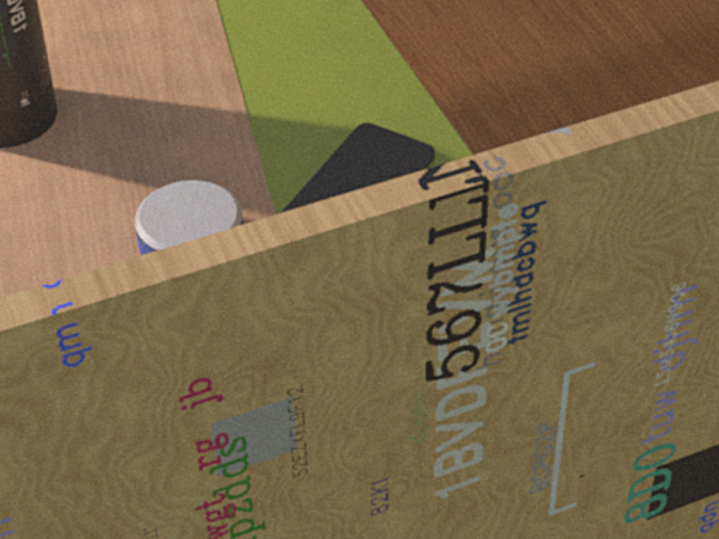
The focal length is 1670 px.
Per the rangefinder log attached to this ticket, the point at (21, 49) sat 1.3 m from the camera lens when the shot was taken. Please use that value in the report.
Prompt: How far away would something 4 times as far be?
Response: 5.2 m.

